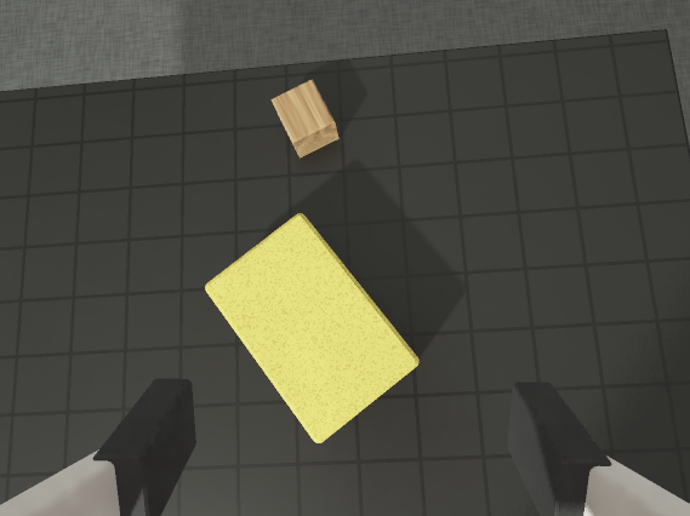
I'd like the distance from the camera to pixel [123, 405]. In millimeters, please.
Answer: about 302 mm
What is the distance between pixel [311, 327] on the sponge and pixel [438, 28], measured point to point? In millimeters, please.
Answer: about 1070 mm
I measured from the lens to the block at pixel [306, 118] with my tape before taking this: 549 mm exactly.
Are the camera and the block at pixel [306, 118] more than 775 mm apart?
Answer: no
